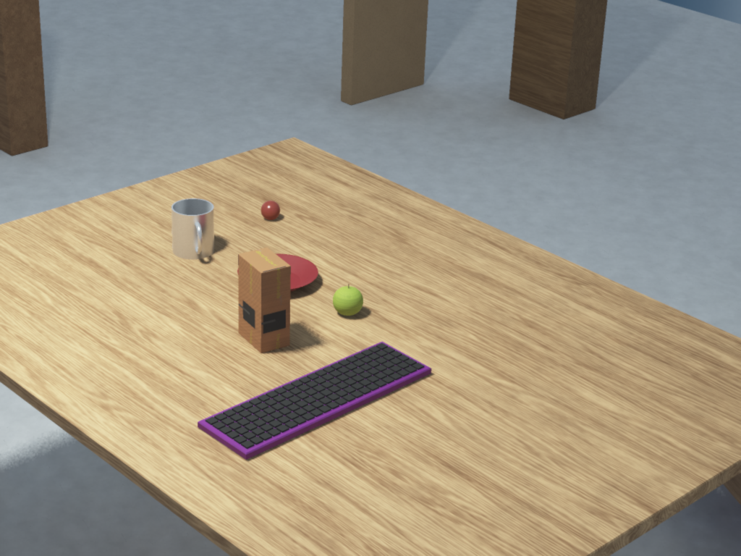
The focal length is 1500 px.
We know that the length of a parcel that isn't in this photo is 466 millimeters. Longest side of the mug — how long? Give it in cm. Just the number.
13
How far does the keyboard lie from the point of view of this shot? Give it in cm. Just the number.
261
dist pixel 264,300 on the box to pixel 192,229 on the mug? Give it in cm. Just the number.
42
